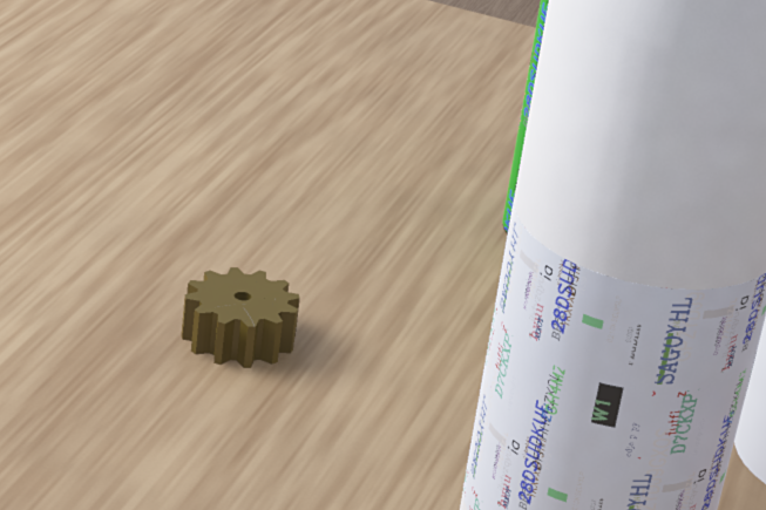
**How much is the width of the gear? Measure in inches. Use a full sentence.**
The width of the gear is 1.8 inches.

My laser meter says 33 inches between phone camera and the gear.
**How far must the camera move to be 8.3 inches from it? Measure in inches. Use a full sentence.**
Going by the figure you gave, it's 24.7 inches.

